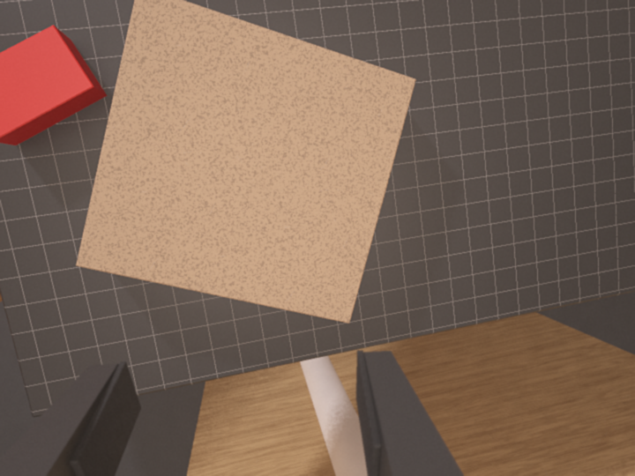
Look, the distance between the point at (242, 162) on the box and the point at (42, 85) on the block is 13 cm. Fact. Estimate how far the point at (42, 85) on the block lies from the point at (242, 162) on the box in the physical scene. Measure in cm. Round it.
13 cm
